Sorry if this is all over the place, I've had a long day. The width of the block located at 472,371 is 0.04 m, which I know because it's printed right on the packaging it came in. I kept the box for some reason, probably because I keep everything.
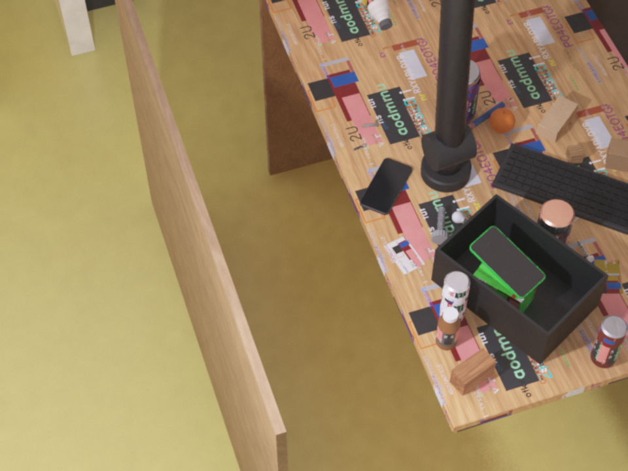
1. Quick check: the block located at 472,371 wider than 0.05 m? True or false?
False.
